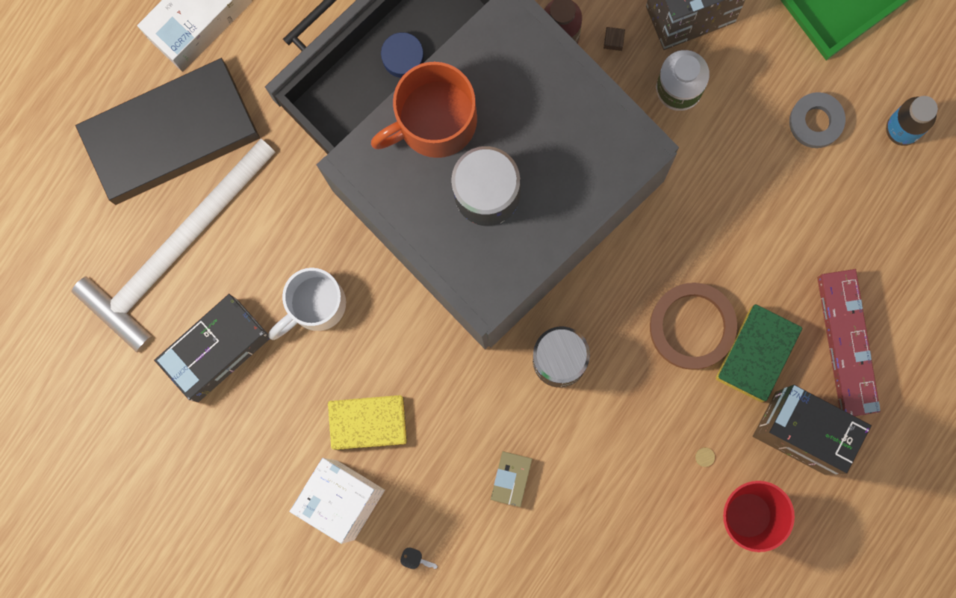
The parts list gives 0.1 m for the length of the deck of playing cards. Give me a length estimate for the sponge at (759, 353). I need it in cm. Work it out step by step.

Distance ≈ 255.0 cm
Edges: (740, 391), (778, 315)
Span in pixels = √((778 - 740)² + (391 - 315)²) = 85 px
Focal length ≈ 2130 px
Real span = distance × span in pixels / focal length = 255.0 × 85 / 2130 = 10.2 cm
